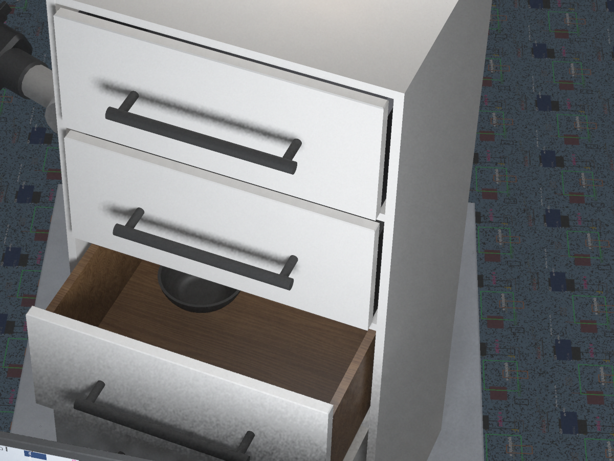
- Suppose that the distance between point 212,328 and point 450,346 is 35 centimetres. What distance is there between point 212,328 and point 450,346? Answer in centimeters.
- 35 centimetres
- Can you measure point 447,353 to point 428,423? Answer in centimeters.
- 9 centimetres
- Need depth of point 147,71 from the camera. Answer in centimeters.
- 180 centimetres
